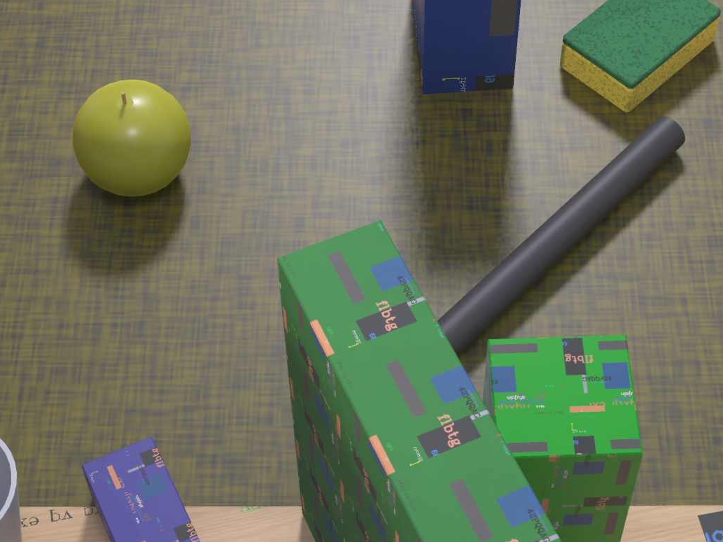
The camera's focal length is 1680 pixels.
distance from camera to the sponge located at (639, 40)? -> 1181 mm.
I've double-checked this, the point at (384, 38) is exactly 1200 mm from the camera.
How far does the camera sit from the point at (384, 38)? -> 1200 mm.
